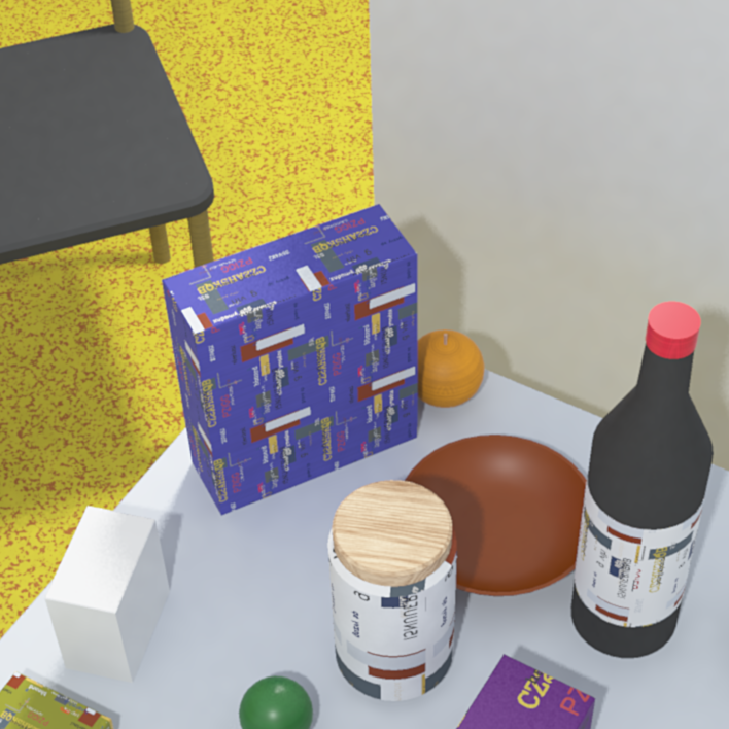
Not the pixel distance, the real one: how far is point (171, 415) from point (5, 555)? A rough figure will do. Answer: Just about 34 cm.
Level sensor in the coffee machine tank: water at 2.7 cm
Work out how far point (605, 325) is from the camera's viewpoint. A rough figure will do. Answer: Depth: 142 cm.
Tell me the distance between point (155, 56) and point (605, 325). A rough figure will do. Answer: Around 113 cm.
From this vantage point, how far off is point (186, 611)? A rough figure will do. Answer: 117 cm or so.
